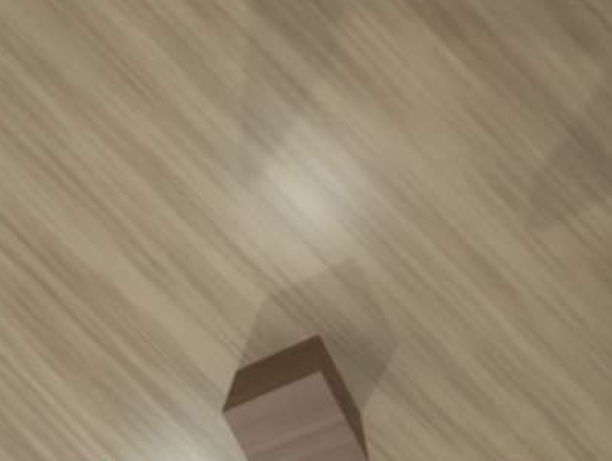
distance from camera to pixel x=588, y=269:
19 cm
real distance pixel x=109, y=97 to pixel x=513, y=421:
17.7 cm
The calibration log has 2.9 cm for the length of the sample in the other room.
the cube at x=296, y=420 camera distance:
16.3 cm
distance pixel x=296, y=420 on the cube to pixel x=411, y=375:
5.1 cm
